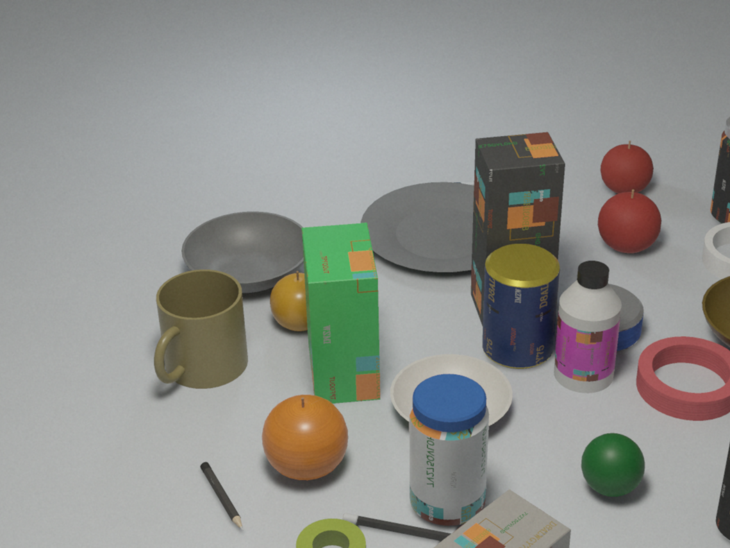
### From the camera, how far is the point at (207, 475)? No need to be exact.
121 cm

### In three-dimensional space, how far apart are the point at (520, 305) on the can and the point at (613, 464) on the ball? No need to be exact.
20 cm

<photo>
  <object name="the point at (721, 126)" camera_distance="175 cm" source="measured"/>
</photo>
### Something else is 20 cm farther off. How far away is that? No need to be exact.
195 cm

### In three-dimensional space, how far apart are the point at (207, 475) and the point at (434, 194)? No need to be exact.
54 cm

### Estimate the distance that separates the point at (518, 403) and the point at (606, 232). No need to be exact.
28 cm

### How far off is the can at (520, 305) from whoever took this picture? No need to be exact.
129 cm

